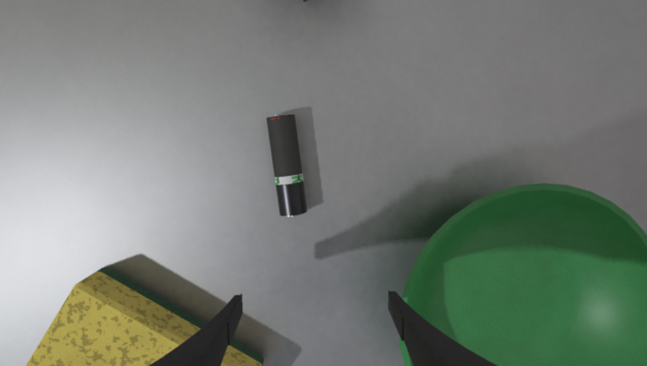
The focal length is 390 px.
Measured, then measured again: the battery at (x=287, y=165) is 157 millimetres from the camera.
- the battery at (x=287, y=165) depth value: 157 millimetres
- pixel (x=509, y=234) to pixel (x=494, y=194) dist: 39 millimetres
